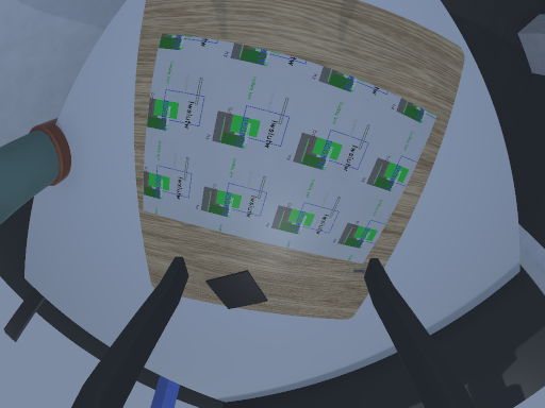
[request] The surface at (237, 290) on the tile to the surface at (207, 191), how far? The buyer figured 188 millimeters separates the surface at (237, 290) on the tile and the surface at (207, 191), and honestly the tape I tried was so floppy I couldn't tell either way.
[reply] 160 millimeters
